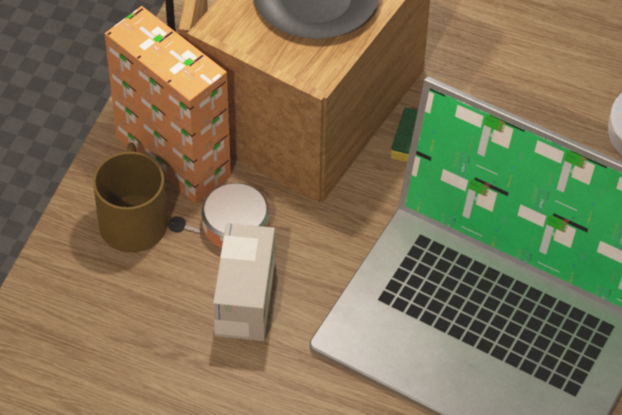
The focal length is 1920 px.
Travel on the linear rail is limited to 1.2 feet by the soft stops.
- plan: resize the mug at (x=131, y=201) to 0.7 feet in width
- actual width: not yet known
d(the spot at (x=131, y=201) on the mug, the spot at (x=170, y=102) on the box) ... 0.6 feet
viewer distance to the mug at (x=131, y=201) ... 8 feet
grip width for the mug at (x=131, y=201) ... 0.3 feet
